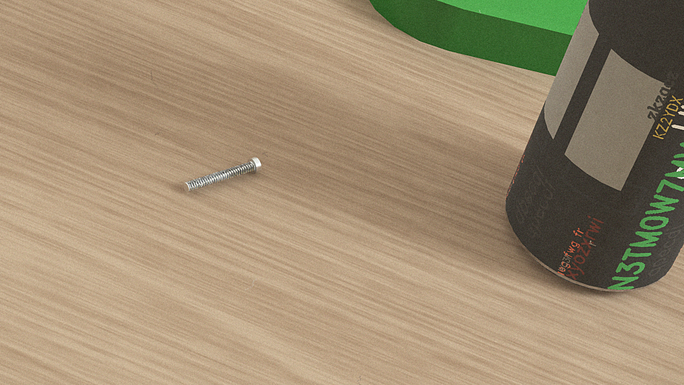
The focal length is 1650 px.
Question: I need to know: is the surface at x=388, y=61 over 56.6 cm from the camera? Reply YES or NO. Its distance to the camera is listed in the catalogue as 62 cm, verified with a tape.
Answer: YES.

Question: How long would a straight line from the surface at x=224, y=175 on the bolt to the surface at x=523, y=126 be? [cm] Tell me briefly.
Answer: Straight line: 12.5 cm.

